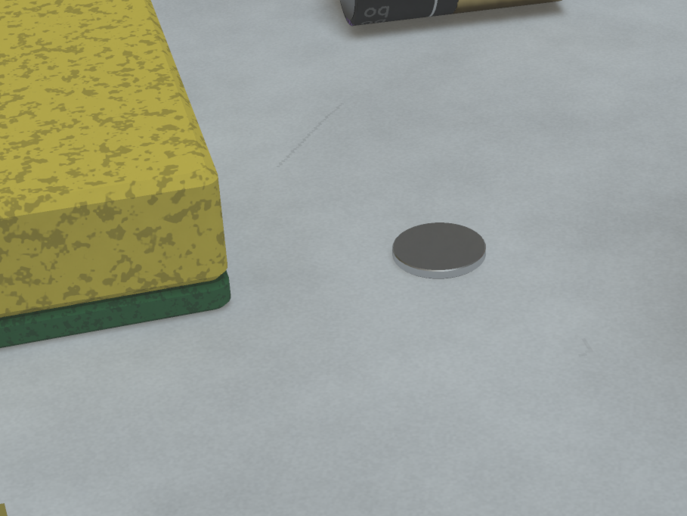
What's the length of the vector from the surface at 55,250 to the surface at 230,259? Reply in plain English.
roughly 4.3 centimetres
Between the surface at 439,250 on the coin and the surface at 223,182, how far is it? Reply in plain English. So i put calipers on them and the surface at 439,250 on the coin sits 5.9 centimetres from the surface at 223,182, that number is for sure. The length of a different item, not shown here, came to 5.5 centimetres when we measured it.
That's given as 5.9 centimetres.
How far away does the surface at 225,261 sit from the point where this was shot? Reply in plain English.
It's 26.1 centimetres away.
